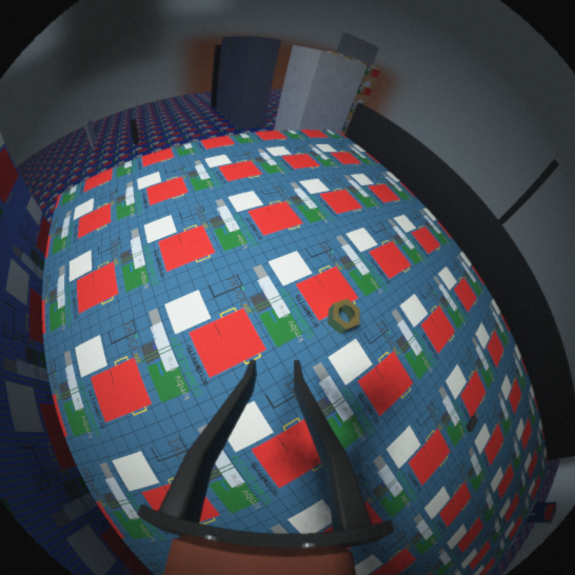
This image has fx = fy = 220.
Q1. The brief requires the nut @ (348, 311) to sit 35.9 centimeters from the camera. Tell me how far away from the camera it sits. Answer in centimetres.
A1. around 29.9 centimeters

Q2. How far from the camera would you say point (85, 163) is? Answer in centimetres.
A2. around 141.6 centimeters

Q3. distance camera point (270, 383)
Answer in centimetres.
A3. around 24.2 centimeters

